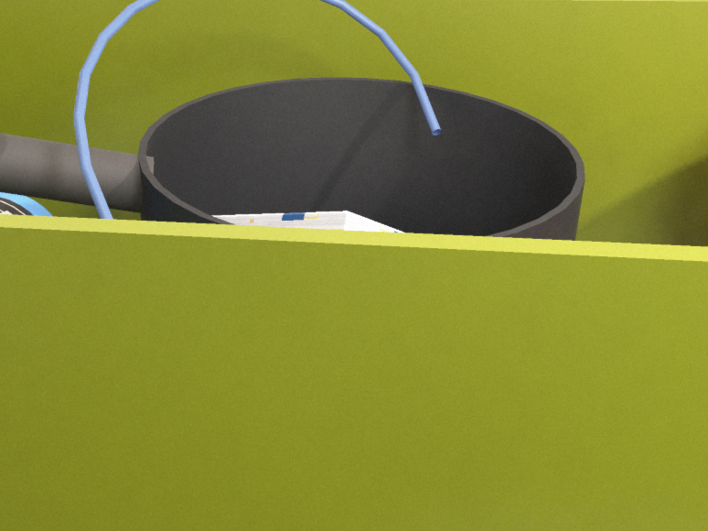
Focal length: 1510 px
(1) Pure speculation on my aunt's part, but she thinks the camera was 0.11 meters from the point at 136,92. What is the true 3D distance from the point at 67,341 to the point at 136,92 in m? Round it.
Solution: 0.41
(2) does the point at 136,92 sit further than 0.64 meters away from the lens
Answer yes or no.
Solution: Yes
